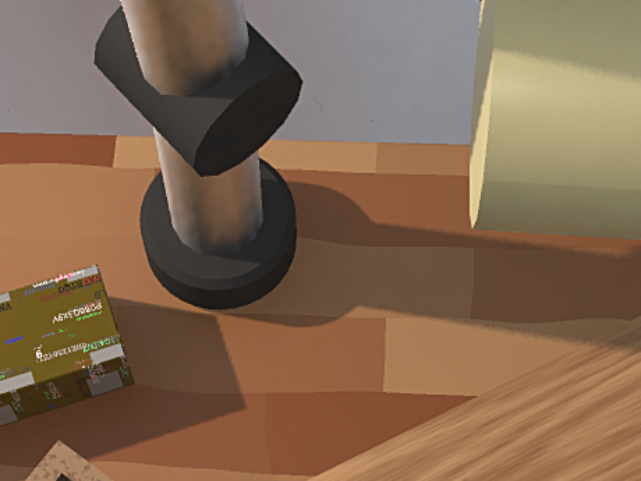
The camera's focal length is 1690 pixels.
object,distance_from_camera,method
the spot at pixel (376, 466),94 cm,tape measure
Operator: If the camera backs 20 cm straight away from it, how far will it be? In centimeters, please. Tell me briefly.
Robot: It works out to 114 cm.
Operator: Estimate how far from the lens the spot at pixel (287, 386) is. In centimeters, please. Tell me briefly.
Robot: The spot at pixel (287, 386) has a depth from the camera of 96 cm.
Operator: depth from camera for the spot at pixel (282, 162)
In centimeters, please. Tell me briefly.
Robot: The distance between the lens and the spot at pixel (282, 162) is 101.5 cm.
